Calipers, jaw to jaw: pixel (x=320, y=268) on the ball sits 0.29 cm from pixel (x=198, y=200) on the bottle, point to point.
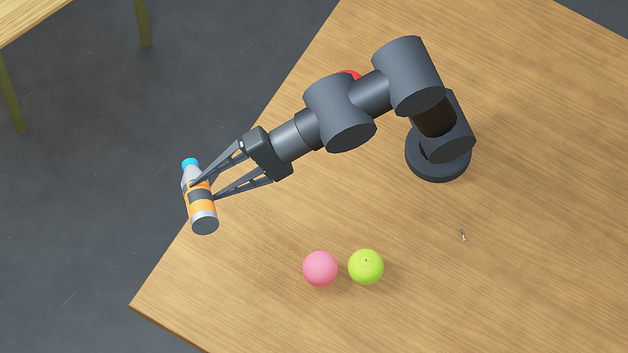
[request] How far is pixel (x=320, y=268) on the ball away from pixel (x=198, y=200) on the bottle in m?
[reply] About 0.29 m, going by the photo. Is 0.29 cm a typo?
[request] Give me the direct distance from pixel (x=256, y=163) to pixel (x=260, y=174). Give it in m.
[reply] 0.04 m
